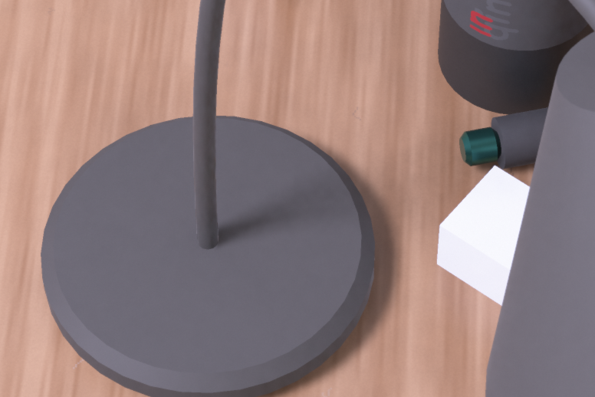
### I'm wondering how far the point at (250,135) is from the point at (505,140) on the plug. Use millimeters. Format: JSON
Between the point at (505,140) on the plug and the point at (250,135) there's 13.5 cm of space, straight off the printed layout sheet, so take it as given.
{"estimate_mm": 135}

